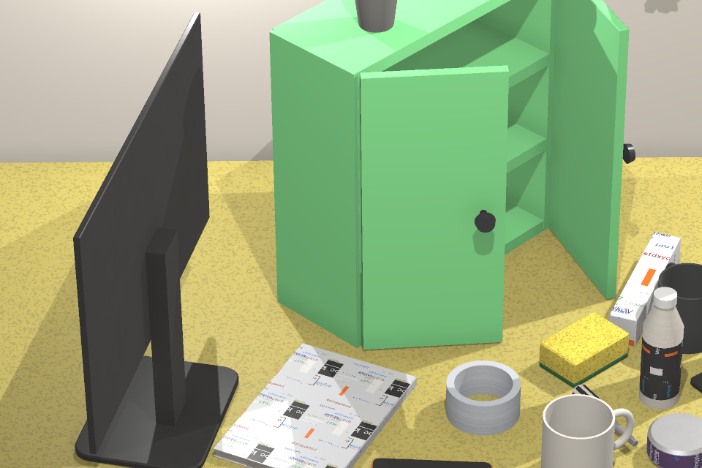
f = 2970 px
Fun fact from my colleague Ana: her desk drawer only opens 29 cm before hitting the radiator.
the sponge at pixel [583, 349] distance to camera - 390 cm
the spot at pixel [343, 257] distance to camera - 391 cm
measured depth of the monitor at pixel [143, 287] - 369 cm
